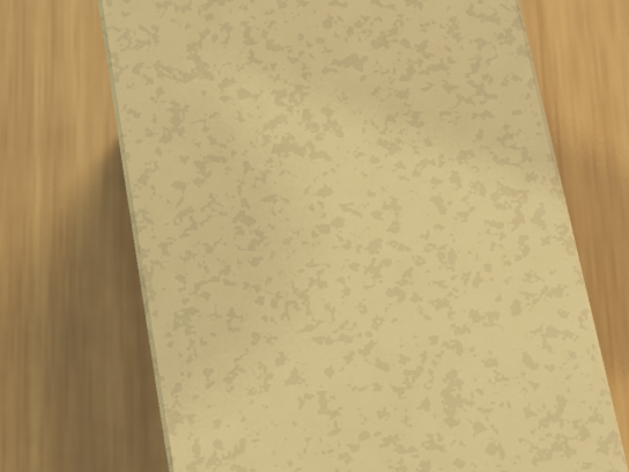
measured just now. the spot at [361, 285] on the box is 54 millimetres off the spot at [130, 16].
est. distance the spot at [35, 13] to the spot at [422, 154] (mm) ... 102
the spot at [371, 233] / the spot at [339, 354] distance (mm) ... 19
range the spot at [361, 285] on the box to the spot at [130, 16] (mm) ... 54
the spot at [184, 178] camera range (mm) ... 374
